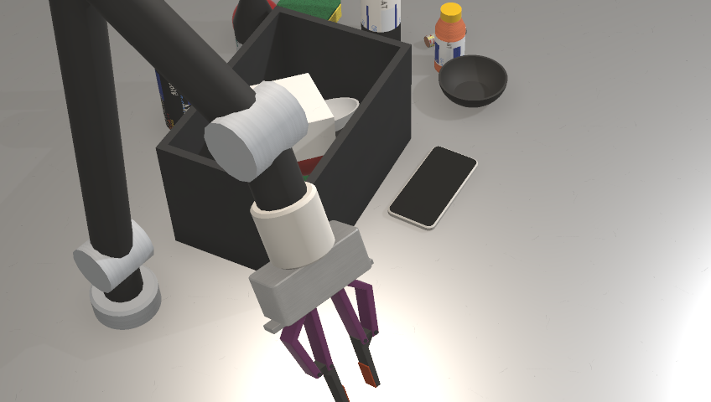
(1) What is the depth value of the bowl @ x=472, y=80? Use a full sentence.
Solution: Relative to the camera, the bowl @ x=472, y=80 sits at a depth of 1.733 metres.
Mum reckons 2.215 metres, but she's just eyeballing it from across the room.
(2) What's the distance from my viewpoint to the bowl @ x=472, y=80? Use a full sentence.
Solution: The camera is separated from the bowl @ x=472, y=80 by 1.733 metres.
